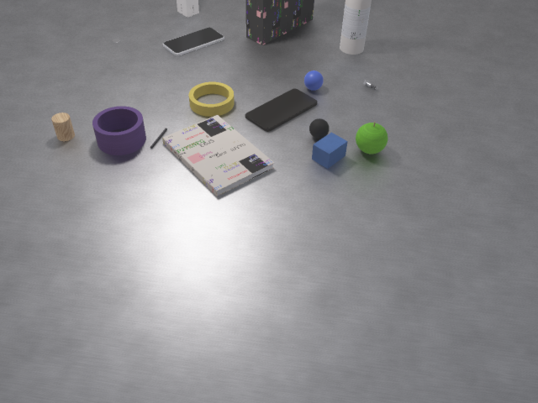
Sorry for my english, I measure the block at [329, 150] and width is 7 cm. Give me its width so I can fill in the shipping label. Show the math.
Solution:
Real size = 7.0 cm (from the question)
There's nothing to calculate: the width is 7.0 cm.
